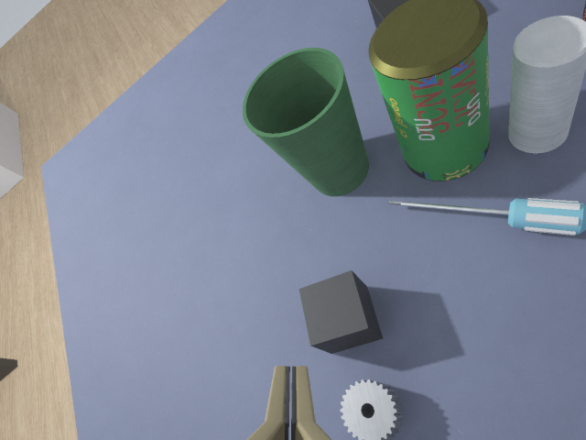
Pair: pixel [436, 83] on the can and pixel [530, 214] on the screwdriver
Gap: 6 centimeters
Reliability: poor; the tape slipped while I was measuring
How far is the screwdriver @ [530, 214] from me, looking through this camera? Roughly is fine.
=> 25 centimeters
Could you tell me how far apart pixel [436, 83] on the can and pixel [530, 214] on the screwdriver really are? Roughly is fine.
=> 11 centimeters
